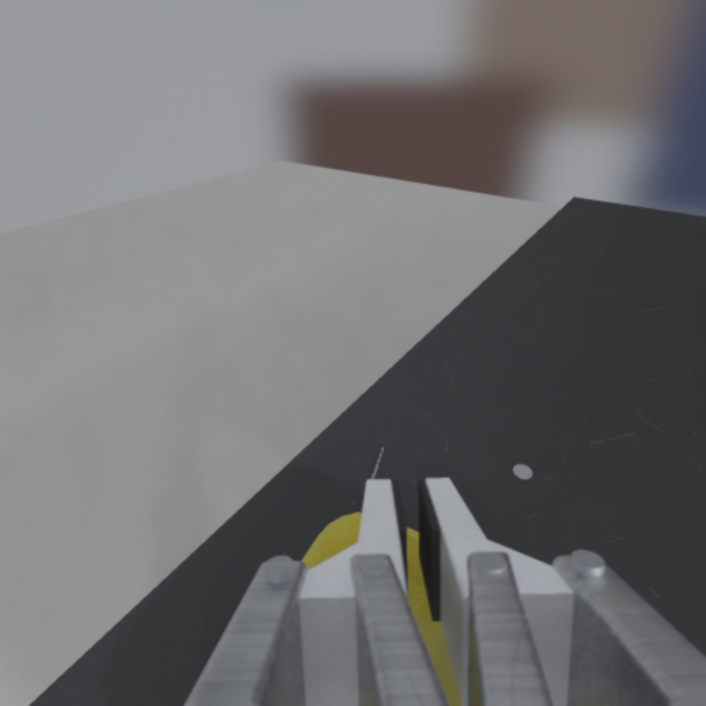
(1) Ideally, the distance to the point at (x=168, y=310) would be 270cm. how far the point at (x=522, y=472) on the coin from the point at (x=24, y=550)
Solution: 157.8cm.
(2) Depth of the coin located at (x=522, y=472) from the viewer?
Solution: 45.3cm.
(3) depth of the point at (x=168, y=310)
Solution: 257.3cm.
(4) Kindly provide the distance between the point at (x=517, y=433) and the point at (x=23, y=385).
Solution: 229.6cm.
